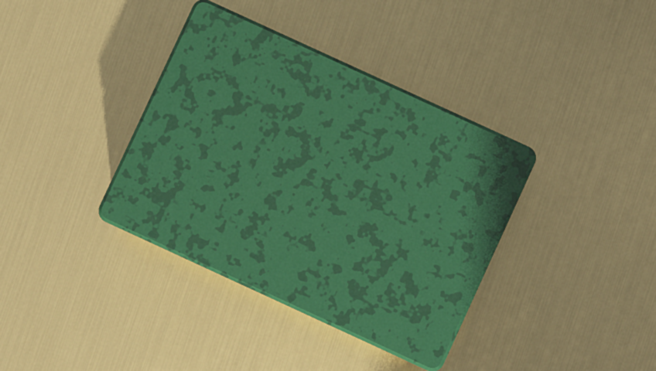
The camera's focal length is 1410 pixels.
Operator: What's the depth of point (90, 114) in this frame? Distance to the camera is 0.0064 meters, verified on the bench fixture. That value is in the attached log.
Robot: I think there's been a mix-up: it looks like 0.412 meters, not 0.0064 meters.
